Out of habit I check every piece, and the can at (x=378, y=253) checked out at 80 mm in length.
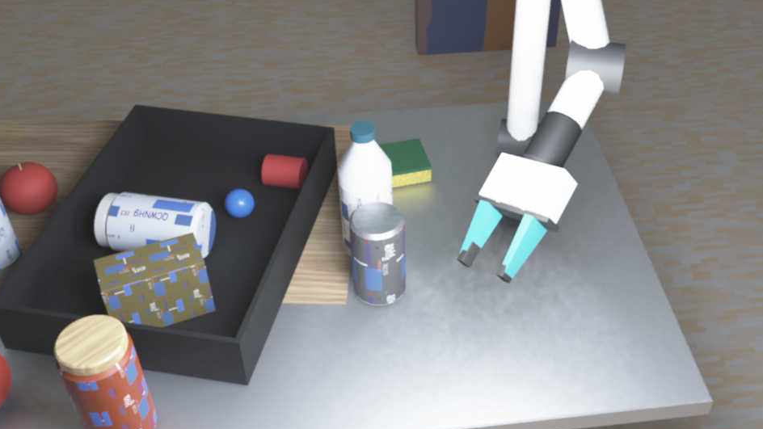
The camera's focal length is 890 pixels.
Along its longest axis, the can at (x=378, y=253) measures 80 mm.
